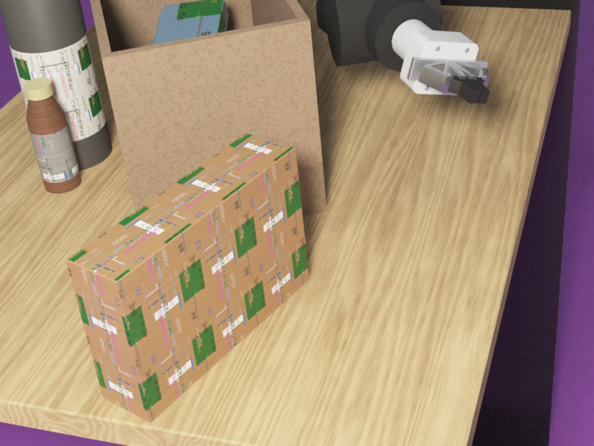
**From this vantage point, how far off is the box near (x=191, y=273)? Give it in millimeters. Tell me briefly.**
846 millimetres, roughly.

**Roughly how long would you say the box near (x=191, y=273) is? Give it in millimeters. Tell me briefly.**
About 236 millimetres, I think.

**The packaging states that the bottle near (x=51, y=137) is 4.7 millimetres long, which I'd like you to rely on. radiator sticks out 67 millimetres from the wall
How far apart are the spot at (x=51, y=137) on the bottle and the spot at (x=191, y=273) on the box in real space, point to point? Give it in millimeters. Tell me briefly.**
roughly 372 millimetres

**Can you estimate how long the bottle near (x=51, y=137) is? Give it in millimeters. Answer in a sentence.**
Roughly 135 millimetres. The 4.7 millimetres figure must have the wrong number or unit.

